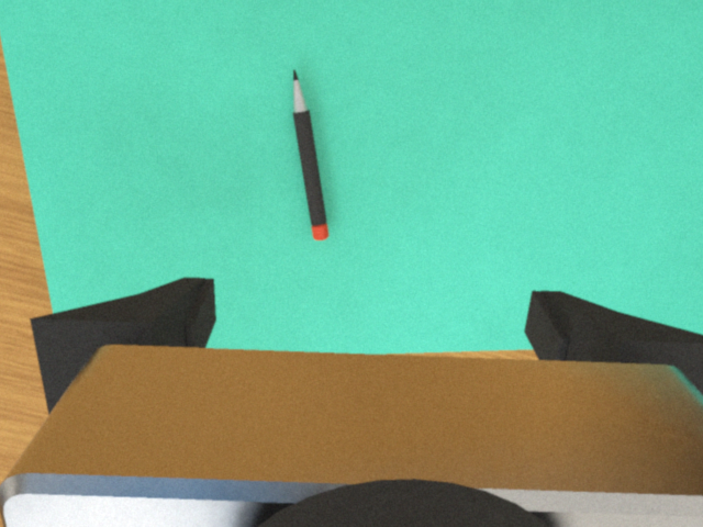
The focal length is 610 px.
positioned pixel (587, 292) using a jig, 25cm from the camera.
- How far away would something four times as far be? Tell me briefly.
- That comes to 100cm.
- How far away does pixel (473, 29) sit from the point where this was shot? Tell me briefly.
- The camera is 21.5cm from pixel (473, 29).
